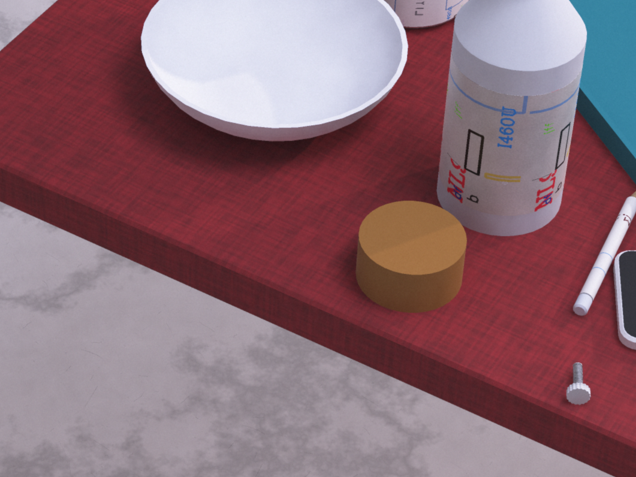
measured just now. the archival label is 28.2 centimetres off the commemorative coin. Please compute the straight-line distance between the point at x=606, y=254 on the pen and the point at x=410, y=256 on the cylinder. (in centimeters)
11.2
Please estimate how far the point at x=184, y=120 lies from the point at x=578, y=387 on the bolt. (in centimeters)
29.4
